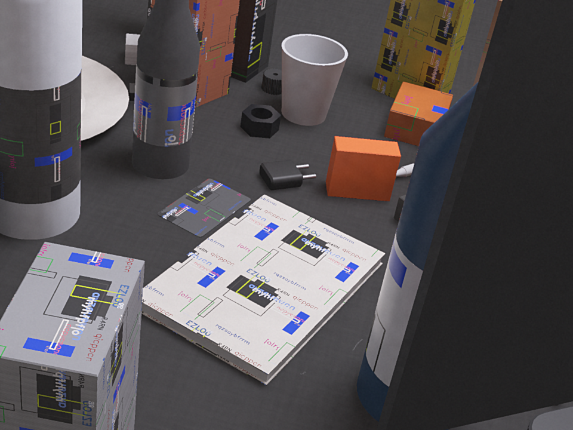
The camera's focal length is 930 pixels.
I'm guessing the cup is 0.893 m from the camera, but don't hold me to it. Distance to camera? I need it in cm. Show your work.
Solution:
Actual size ≈ 6.4 cm
Edge pixels: (282, 80), (338, 80)
Size in pixels = 338 - 282 = 56 px
Depth = focal length * actual size / size in pixels = 930 * 6.4 / 56 = 106.3 cm
